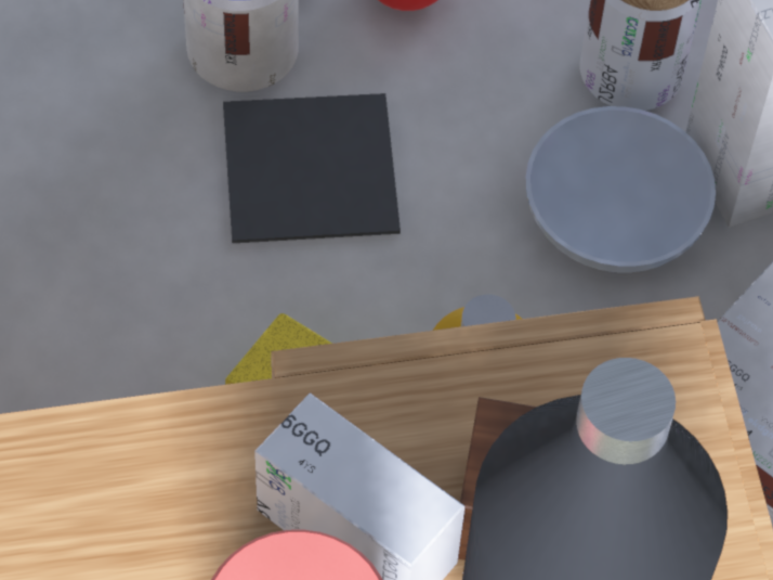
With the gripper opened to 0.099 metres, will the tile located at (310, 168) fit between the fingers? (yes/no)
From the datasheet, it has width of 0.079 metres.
yes
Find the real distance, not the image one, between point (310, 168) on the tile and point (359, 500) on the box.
0.408 metres
